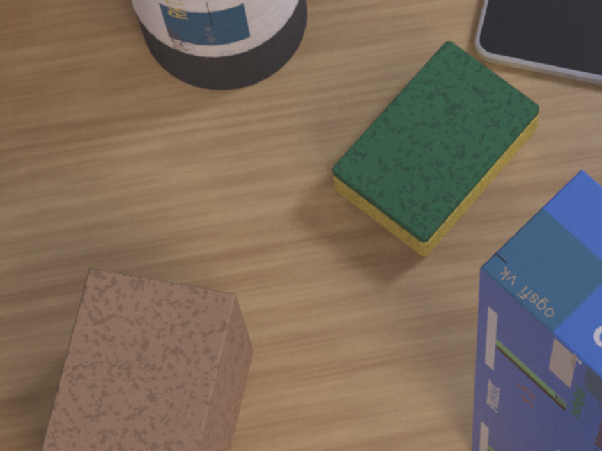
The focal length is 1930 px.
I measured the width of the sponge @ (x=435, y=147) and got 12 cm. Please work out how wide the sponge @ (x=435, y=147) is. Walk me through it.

Actual span = 12.0 cm (given)
No estimate is needed, so the answer is 12.0 cm.
